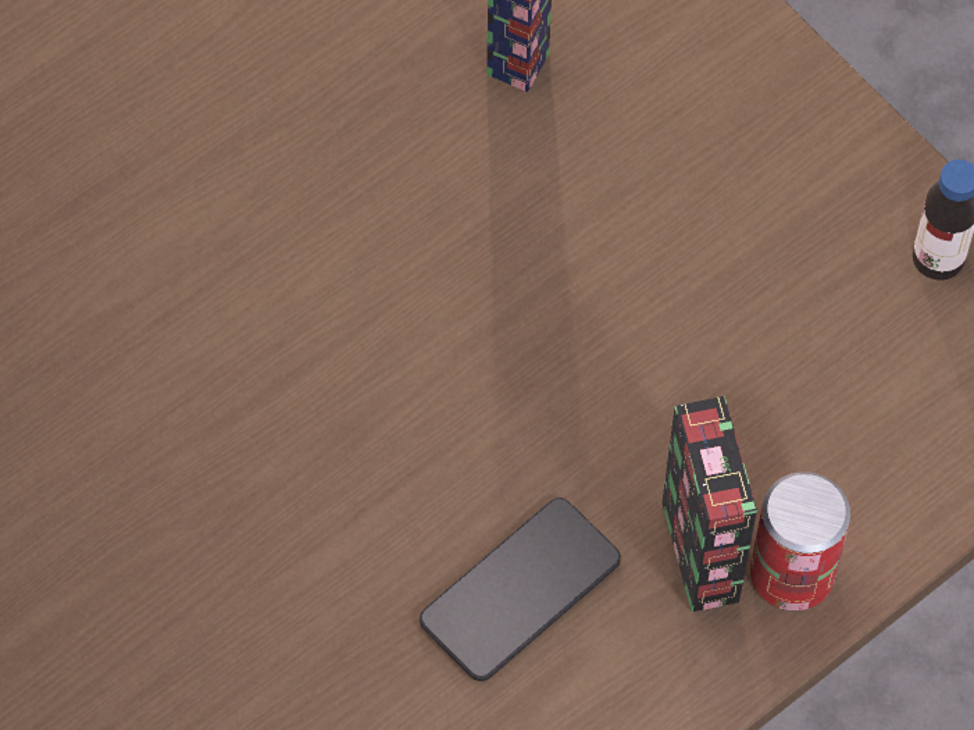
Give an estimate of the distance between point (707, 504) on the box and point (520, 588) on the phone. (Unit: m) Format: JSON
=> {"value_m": 0.22}
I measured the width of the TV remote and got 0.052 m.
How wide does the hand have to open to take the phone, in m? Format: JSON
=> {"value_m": 0.07}
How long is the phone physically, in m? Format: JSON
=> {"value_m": 0.15}
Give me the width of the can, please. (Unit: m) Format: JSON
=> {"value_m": 0.06}
